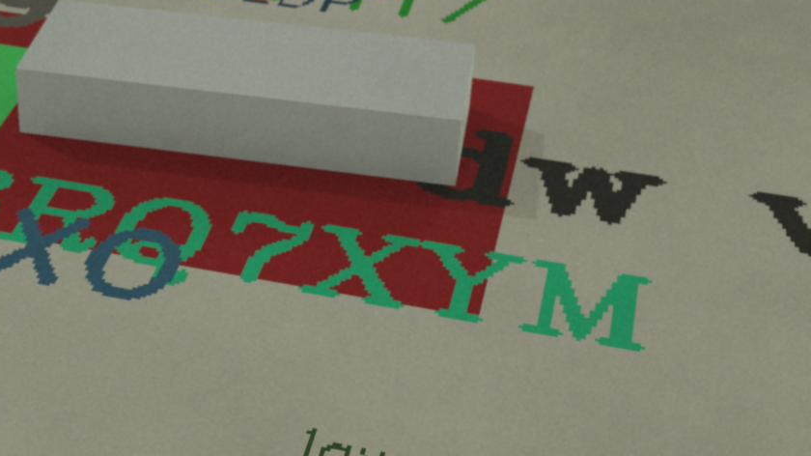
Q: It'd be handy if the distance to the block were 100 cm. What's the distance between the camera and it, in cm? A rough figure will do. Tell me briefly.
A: Along the camera's viewing axis, the block is 33 cm out.
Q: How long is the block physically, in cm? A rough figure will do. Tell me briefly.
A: The true length of the block, not its pixel size, is 9 cm.
